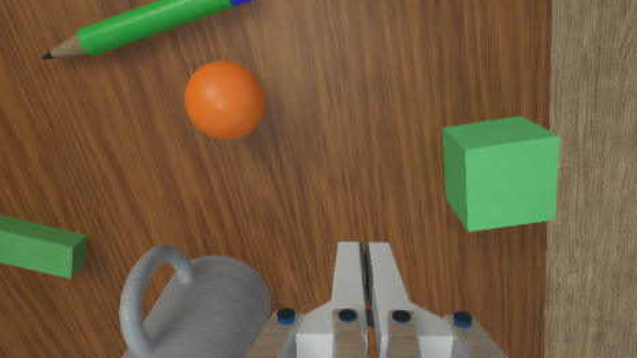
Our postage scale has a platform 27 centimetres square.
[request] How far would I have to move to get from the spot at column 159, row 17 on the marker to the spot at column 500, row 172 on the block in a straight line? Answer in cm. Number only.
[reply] 20
